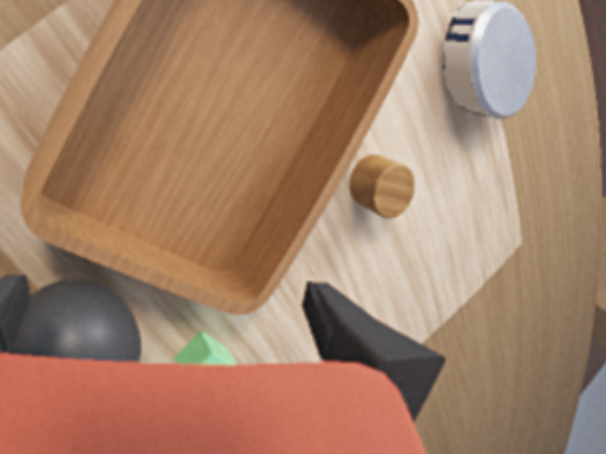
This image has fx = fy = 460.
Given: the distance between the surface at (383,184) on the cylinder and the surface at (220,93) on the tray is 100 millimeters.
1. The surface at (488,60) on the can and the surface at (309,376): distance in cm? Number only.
24.6
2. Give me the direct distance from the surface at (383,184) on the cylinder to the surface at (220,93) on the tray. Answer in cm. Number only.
10
